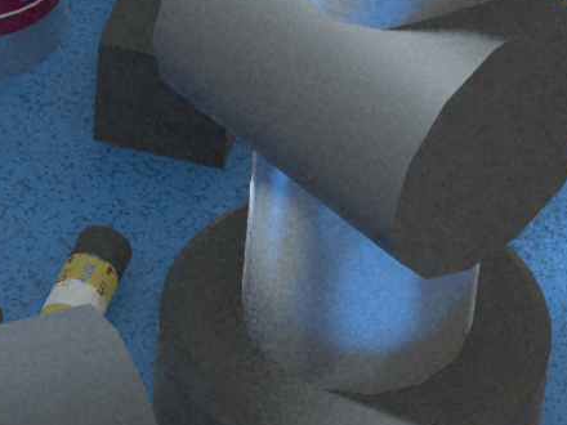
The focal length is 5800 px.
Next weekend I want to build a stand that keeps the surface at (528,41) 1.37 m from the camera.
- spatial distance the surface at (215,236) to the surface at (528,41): 0.13 m
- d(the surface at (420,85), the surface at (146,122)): 0.18 m
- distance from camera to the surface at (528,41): 1.17 m
